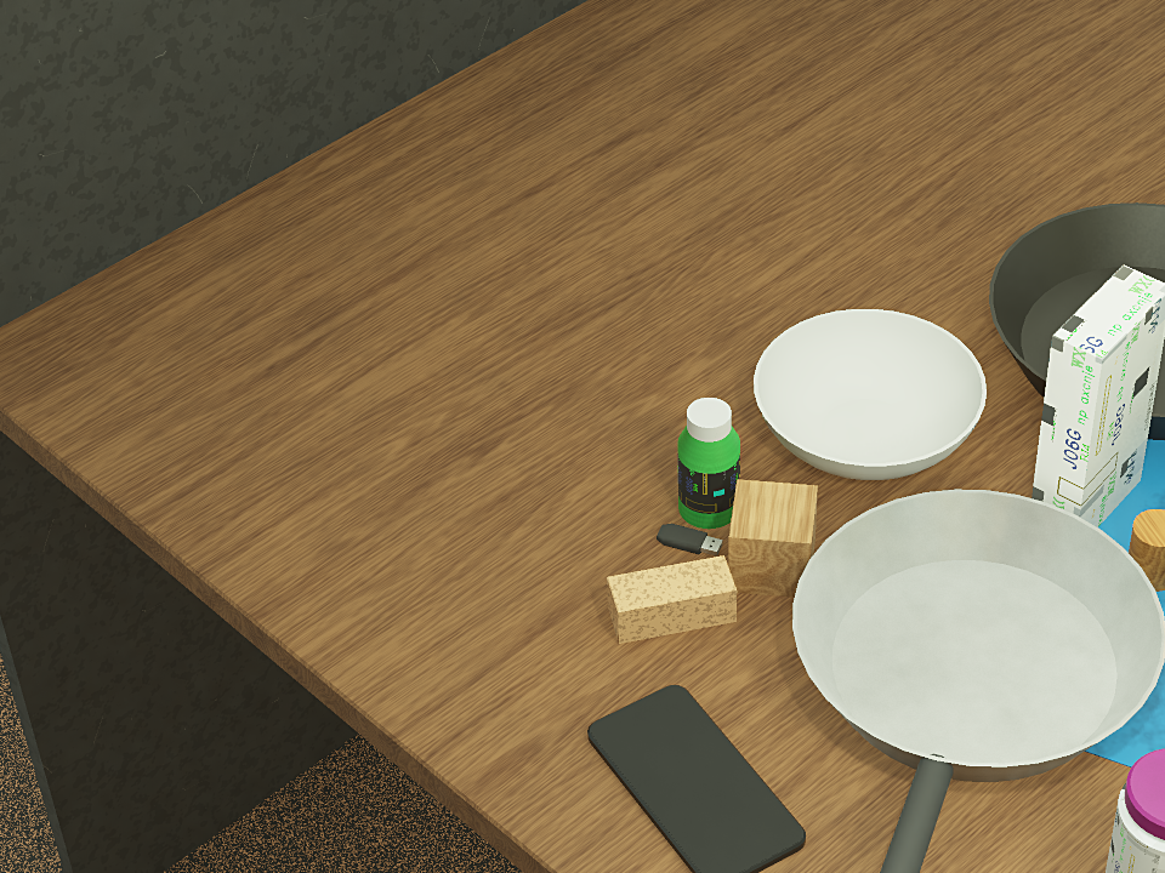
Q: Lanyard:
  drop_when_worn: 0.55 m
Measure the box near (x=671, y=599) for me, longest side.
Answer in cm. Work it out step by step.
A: Distance from the camera ≈ 167.4 cm
Endpoints: (610, 611), (735, 587)
Span in the image = √((735 − 610)² + (611 − 587)²) = 127 px
Focal length ≈ 2550 px
Actual span = distance from the camera × span in the image ÷ focal length = 167.4 × 127 ÷ 2550 = 8.3 cm
